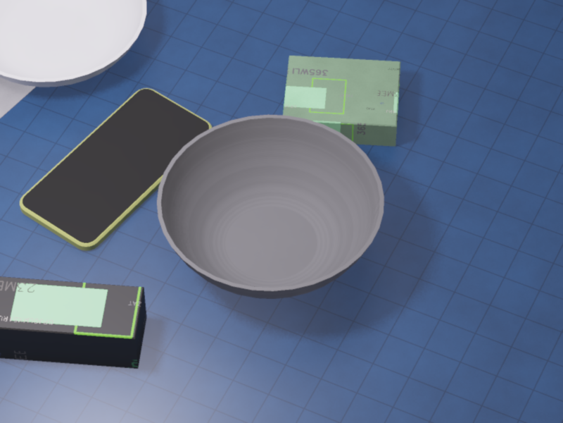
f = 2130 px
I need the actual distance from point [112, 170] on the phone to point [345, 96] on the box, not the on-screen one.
About 19 cm
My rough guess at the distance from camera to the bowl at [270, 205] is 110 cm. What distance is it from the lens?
About 161 cm
